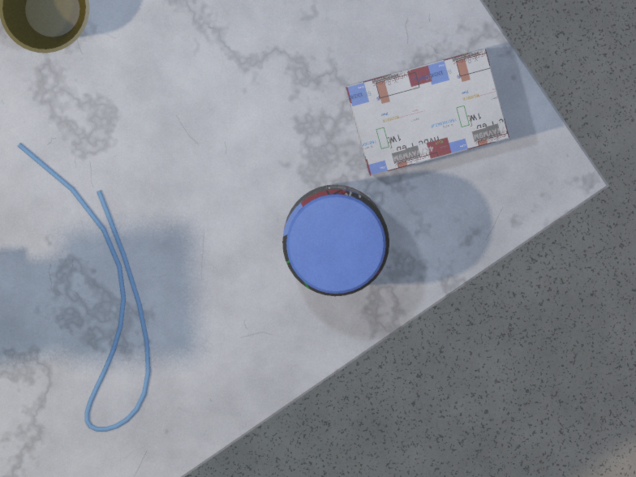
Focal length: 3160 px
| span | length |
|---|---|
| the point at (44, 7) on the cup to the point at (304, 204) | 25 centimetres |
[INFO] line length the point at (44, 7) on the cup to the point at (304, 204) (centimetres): 25
